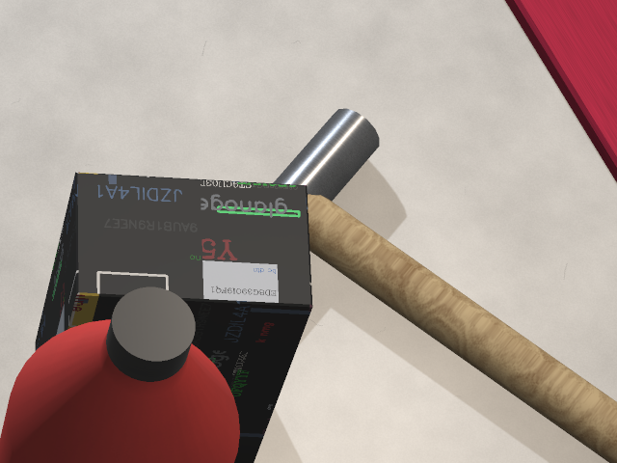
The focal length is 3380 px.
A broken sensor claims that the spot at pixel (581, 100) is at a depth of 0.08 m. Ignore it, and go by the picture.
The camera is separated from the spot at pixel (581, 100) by 1.65 m.
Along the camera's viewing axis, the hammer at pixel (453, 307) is 1.56 m out.
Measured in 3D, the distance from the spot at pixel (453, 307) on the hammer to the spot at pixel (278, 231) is 0.17 m.
